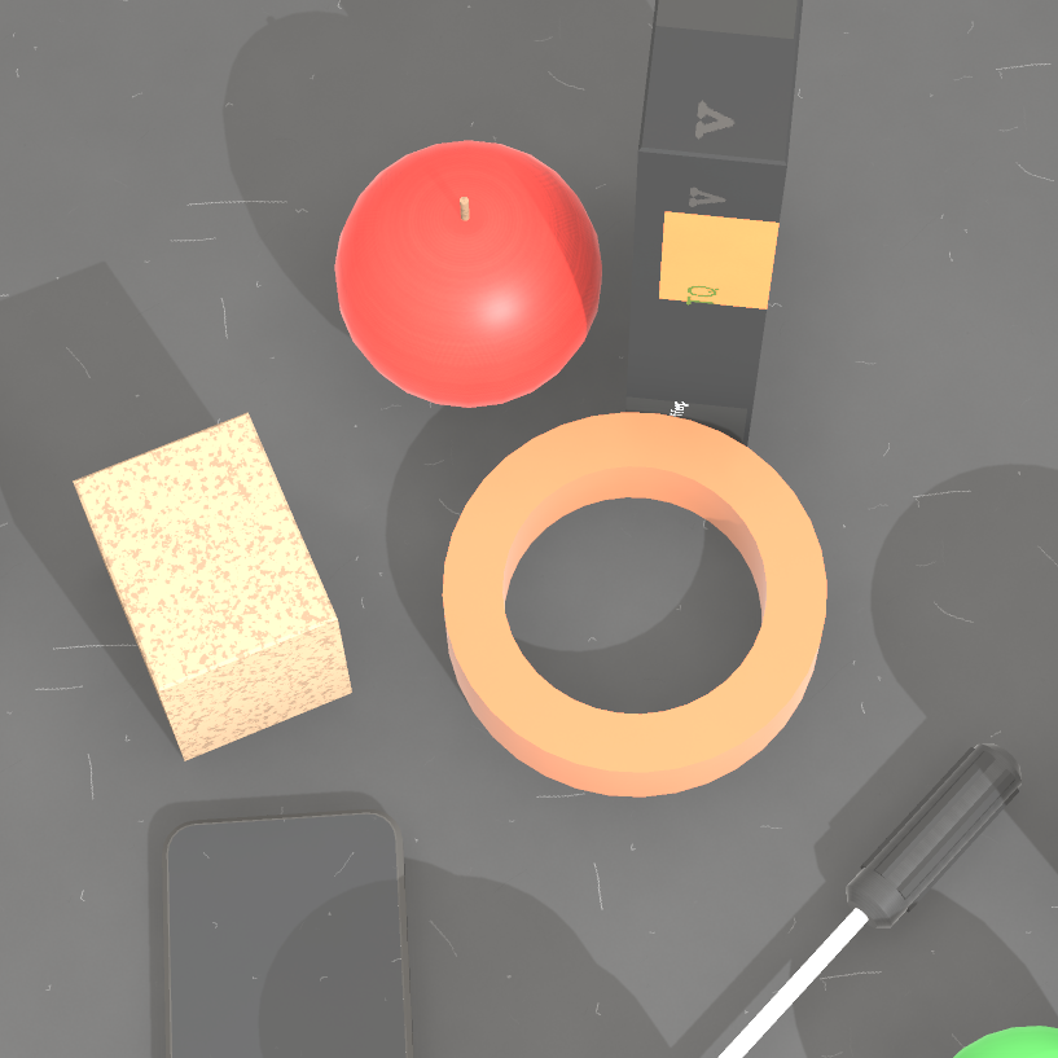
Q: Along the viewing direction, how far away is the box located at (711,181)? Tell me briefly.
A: Maybe 30.2 inches.
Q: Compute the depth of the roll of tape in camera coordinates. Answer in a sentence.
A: The depth is 35.4 inches.
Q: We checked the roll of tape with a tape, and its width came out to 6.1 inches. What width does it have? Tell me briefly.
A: 6.1 inches
